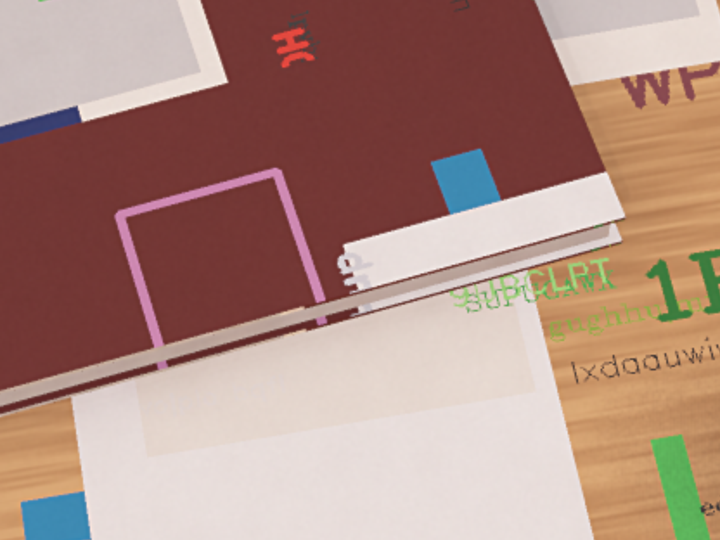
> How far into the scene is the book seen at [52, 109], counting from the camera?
About 18.5 inches.
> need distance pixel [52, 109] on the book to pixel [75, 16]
About 0.8 inches.
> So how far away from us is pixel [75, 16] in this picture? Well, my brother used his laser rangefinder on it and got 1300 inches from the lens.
It looks closer to 18.9 inches, so I'd double-check that 1300 inches.
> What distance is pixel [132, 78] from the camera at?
About 18.6 inches.
